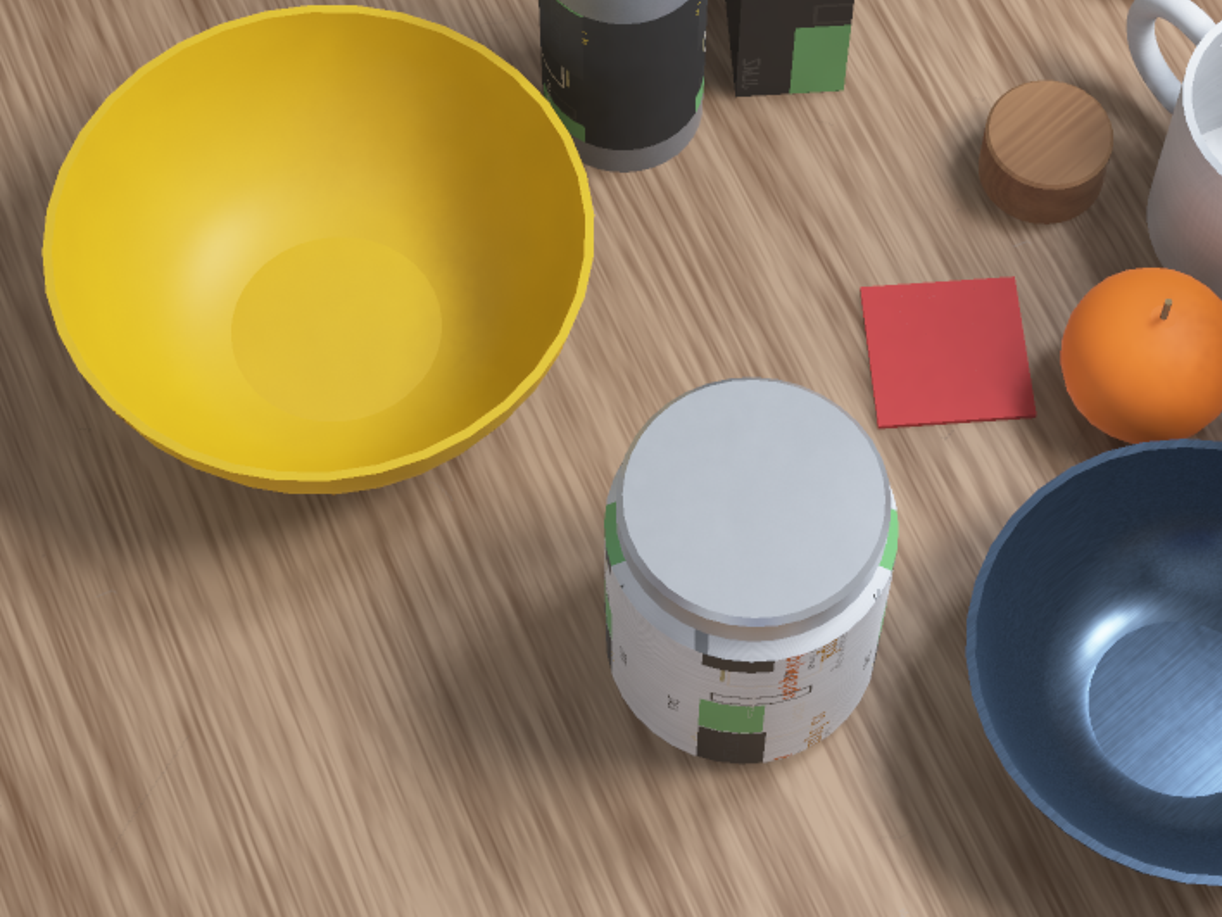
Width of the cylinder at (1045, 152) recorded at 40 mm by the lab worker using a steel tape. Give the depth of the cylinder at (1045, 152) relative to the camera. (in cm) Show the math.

Actual span = 4.0 cm (given)
Opposite edges: (984, 136), (1106, 167)
Apparent span = √((1106 - 984)² + (167 - 136)²) = 126 px
Focal length ≈ 3010 px
Distance from the camera = focal length × actual span / apparent span = 3010 × 4.0 / 126 = 95.6 cm
